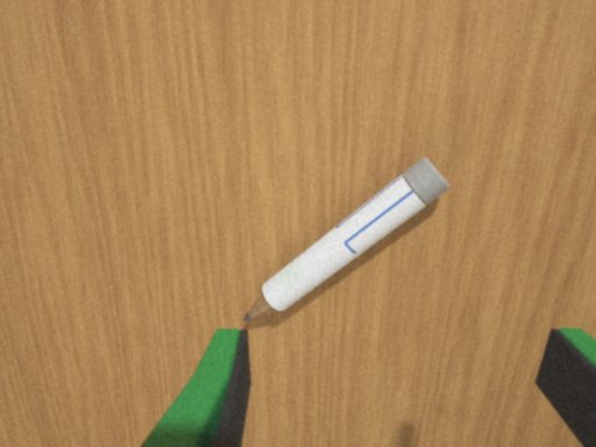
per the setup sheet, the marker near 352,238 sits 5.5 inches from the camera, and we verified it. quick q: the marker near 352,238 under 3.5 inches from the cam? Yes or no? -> No.
